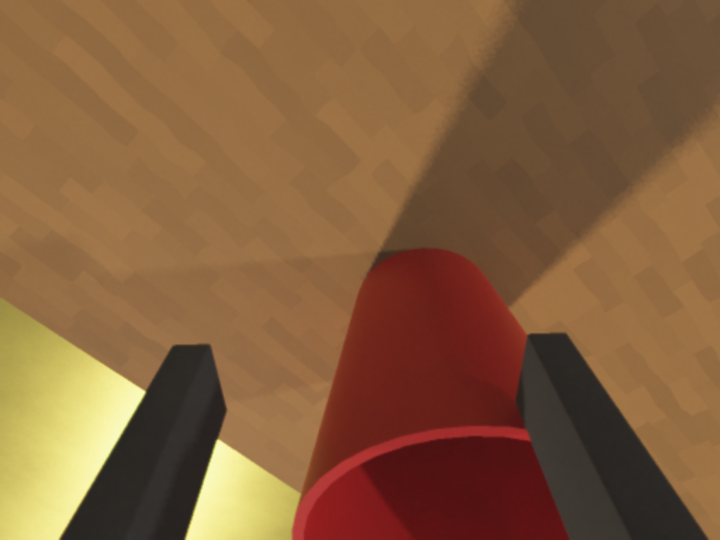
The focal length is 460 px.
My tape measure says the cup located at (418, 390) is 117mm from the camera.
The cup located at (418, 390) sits 117mm from the camera.
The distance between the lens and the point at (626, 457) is 72mm.
